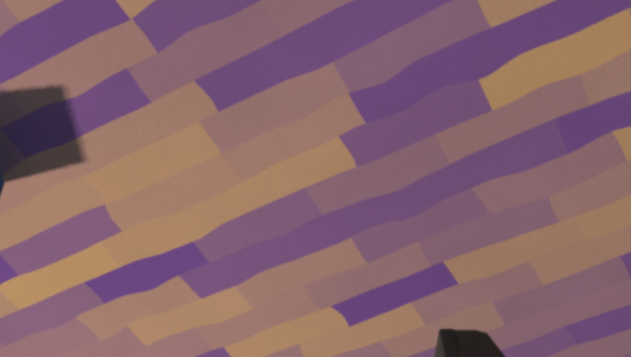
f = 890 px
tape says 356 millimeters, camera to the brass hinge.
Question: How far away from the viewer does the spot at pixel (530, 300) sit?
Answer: The camera is 226 millimeters from the spot at pixel (530, 300).

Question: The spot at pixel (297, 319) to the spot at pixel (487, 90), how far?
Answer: roughly 78 millimeters

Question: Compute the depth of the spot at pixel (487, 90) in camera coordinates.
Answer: It's about 184 millimeters away.

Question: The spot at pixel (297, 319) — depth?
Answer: It's roughly 225 millimeters from the lens.

